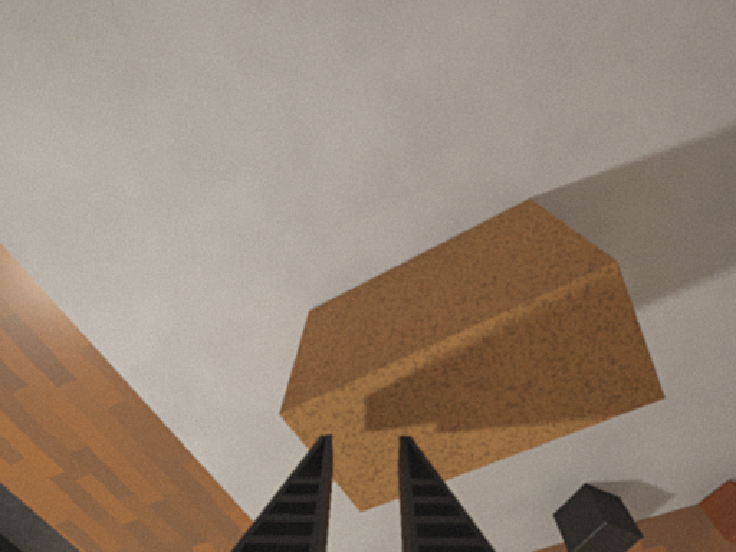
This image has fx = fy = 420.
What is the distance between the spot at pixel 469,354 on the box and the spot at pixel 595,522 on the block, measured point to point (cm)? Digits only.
19
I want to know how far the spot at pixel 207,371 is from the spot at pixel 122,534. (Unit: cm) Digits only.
16.2
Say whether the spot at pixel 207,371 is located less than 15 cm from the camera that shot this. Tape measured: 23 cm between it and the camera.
no
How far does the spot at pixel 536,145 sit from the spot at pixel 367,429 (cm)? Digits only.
13.5
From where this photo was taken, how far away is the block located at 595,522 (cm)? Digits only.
24.3
